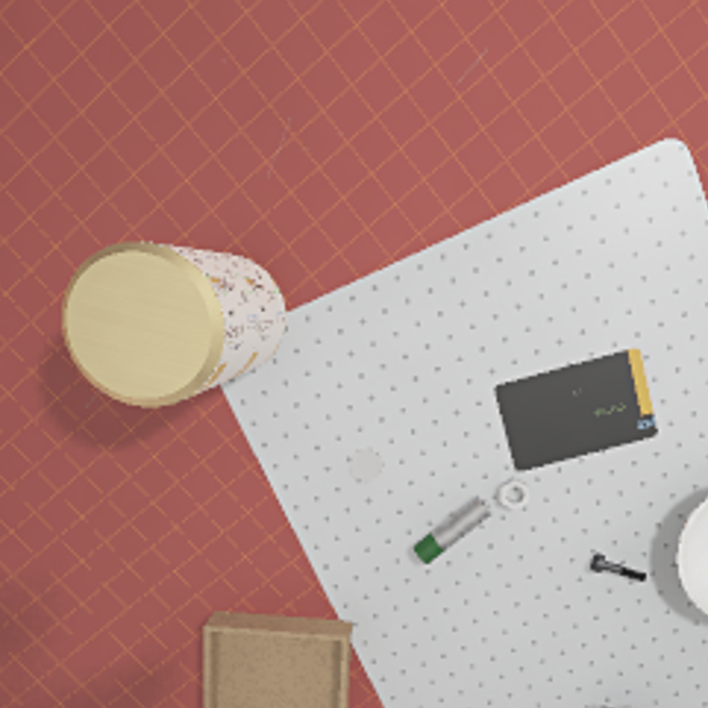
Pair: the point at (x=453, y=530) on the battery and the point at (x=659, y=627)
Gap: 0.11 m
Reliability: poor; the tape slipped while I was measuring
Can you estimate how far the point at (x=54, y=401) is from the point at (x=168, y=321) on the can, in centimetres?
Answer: 17.8 centimetres
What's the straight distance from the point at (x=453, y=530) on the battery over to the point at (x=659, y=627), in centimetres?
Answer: 14.6 centimetres
